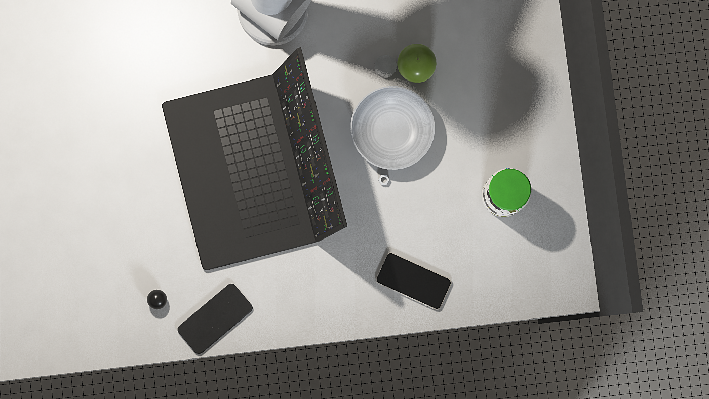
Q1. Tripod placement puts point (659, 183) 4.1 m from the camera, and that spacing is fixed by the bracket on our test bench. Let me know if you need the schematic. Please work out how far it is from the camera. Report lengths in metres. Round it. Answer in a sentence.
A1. The distance between the lens and point (659, 183) is 4.1 m.

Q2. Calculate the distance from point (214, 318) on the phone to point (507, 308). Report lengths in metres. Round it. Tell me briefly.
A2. Straight-line distance, point (214, 318) on the phone to point (507, 308): 0.6 m.

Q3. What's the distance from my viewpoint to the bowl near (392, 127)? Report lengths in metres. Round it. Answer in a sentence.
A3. The distance between the lens and the bowl near (392, 127) is 3.1 m.

